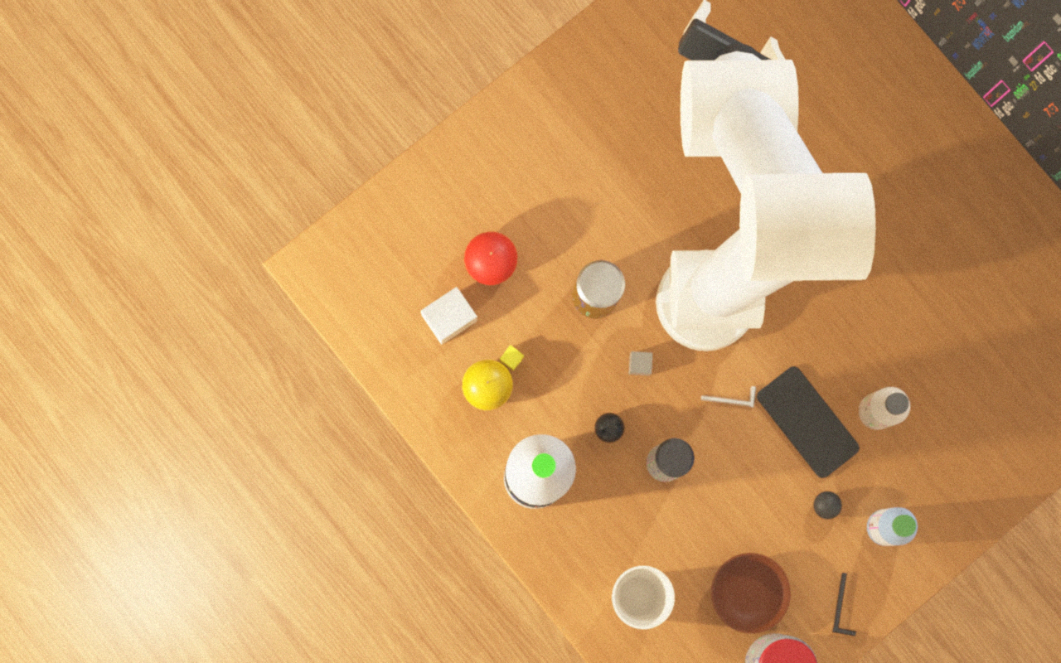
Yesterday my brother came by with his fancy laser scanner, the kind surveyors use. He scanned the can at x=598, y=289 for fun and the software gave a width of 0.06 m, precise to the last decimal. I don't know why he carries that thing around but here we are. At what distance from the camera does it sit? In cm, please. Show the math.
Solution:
True span ≈ 6.0 cm, as given
Edge pixels: (577, 279), (618, 299)
Apparent span = √((618 − 577)² + (299 − 279)²) = 46 px
Focal length ≈ 1840 px
Depth = focal length × true span ÷ apparent span = 1840 × 6.0 ÷ 46 = 240.0 cm
